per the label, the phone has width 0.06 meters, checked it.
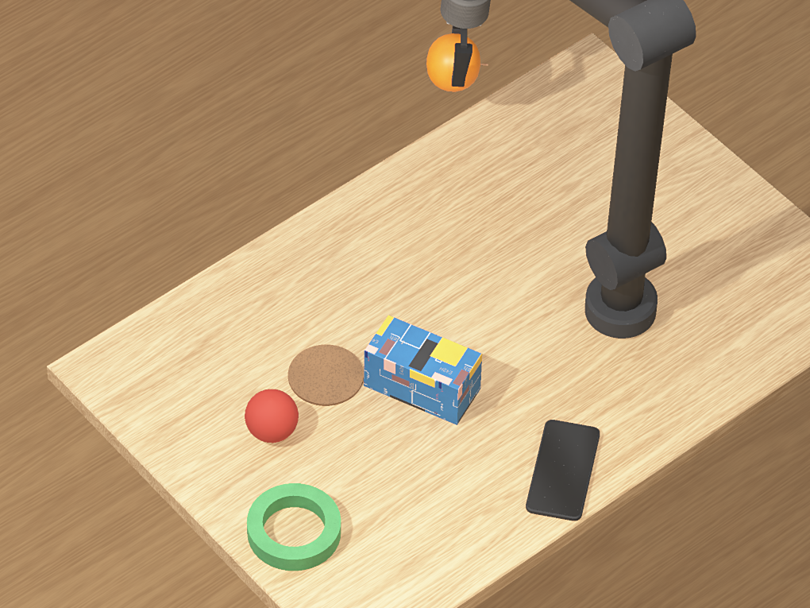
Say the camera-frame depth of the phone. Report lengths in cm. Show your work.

Physical size = 6.0 cm (your figure)
Edge pixels: (535, 463), (590, 476)
Size in pixels = √((590 - 535)² + (476 - 463)²) = 57 px
Focal length ≈ 3560 px
Depth = focal length · physical size / size in pixels = 3560 · 6.0 / 57 = 374.7 cm
